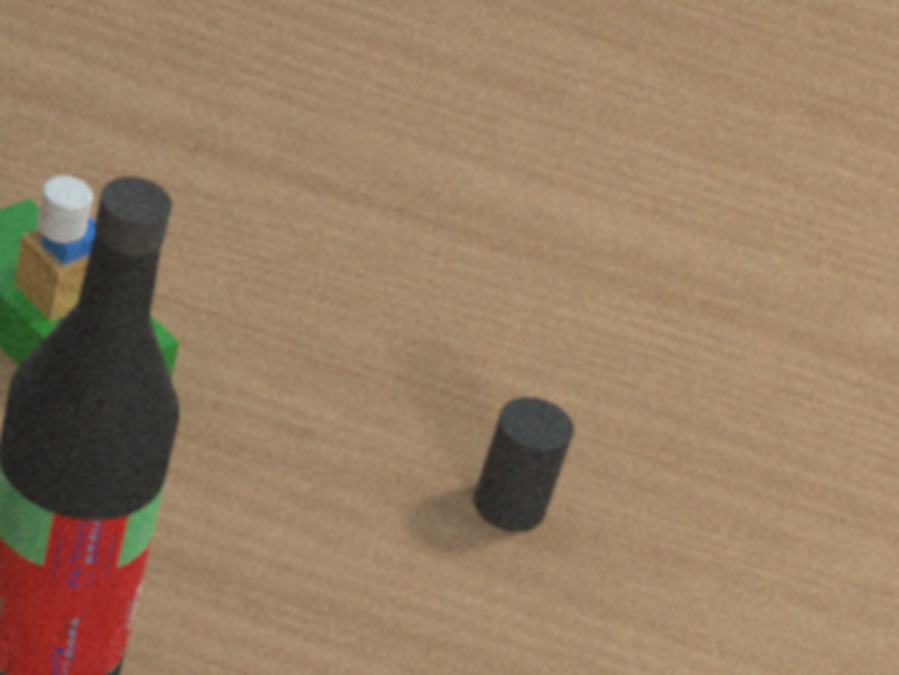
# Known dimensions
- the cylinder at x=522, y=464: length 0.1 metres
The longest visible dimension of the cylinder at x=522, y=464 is 0.1 metres.
